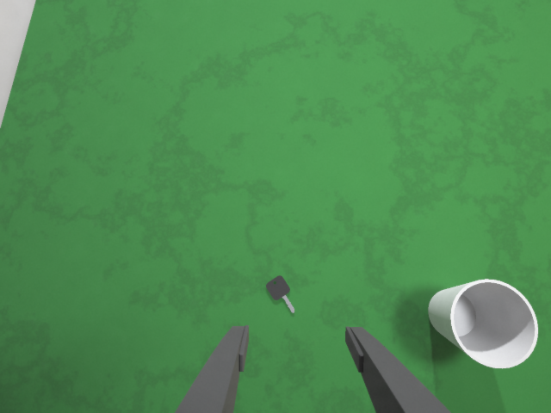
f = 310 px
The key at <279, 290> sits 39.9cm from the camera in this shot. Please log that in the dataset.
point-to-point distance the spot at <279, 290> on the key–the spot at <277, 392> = 12cm
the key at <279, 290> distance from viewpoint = 39.9cm
